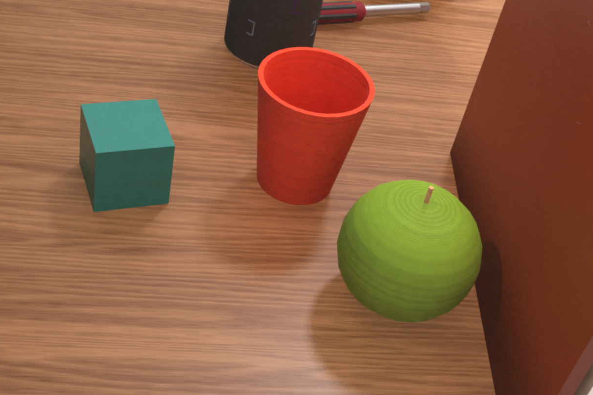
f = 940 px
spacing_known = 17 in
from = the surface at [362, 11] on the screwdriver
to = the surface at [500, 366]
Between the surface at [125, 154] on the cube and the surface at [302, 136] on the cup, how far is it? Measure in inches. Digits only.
4.9
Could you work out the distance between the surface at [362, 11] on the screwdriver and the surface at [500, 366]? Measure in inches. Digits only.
17
